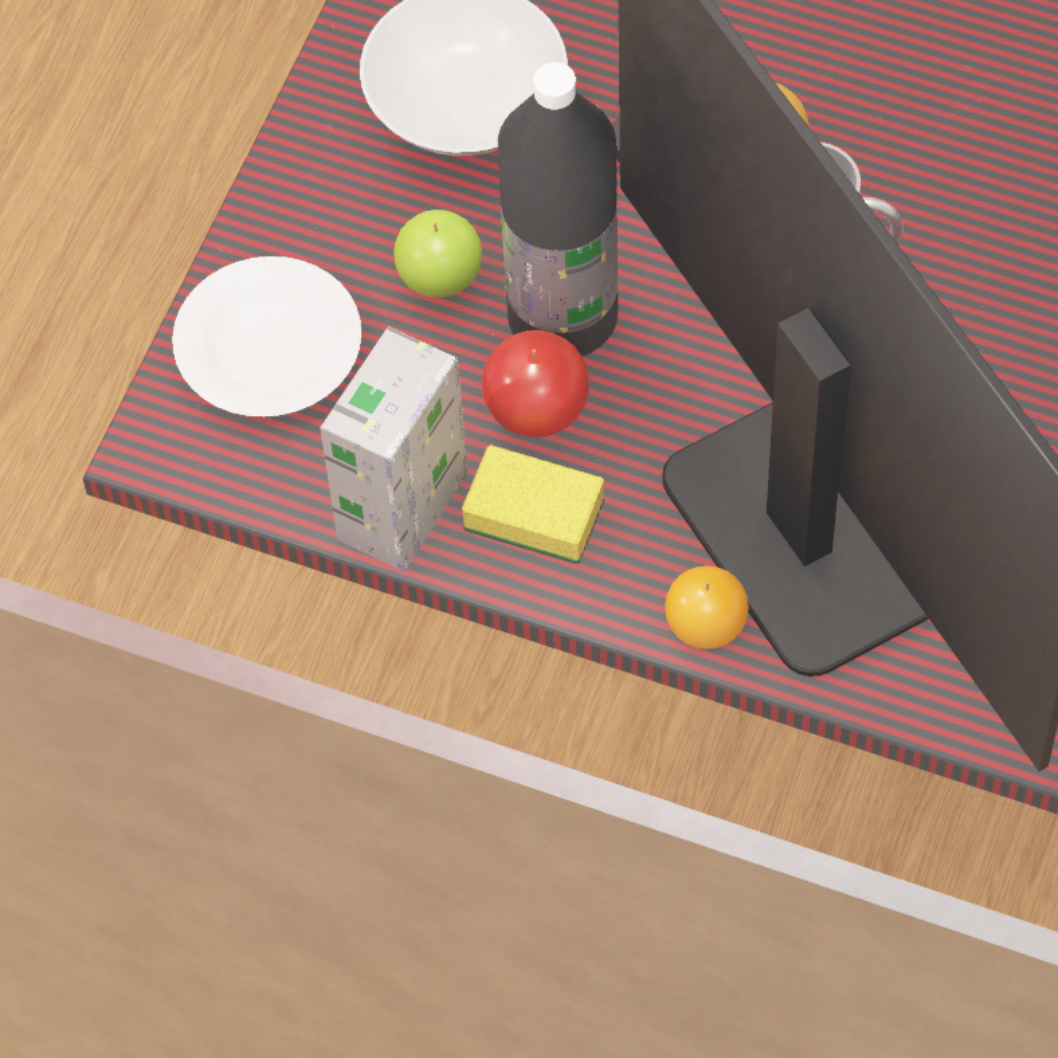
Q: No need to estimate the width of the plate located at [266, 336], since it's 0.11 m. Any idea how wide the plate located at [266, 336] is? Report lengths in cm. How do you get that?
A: True size ≈ 11.0 cm, as given
Answer: 11.0 cm
